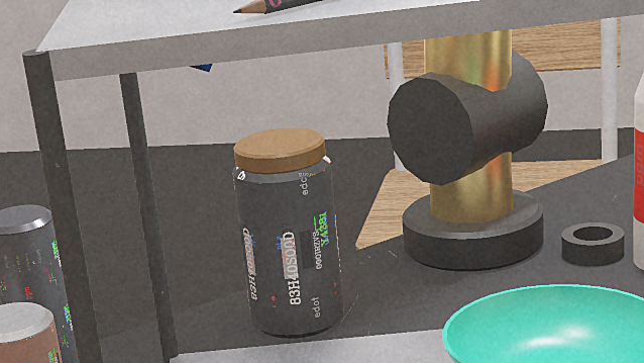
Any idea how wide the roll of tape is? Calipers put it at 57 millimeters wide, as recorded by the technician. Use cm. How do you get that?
True size = 5.7 cm, as given
No estimate is needed, so the answer is 5.7 cm.
